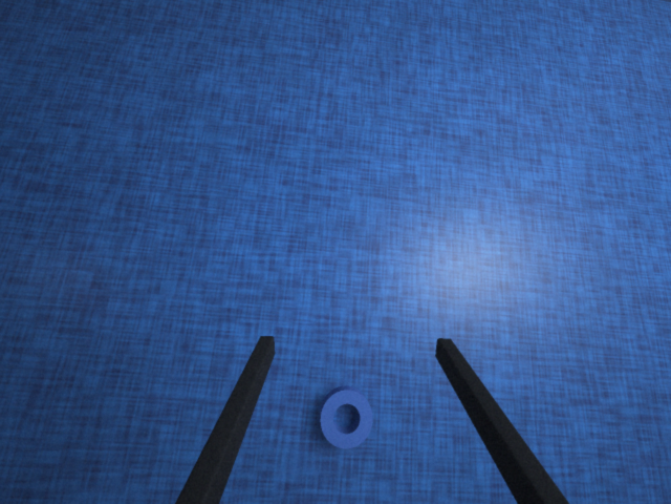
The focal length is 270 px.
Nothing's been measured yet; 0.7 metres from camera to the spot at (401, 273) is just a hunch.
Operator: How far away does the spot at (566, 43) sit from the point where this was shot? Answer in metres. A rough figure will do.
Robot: 0.52 metres
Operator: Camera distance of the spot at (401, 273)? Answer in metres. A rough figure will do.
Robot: 0.38 metres
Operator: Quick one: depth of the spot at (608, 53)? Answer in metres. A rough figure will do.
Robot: 0.52 metres
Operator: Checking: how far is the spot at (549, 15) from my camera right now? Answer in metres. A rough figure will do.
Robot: 0.53 metres
